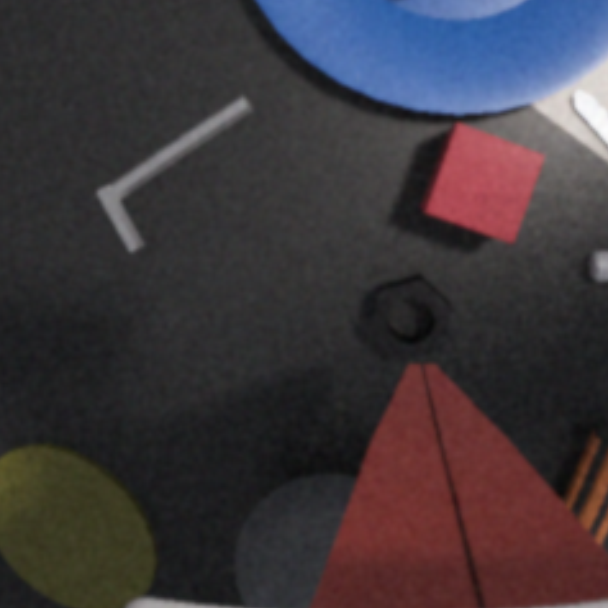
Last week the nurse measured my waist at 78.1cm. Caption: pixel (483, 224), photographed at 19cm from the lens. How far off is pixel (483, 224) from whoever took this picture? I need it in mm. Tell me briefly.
It's 190 mm.
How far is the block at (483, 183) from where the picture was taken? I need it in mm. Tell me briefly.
It's 187 mm away.
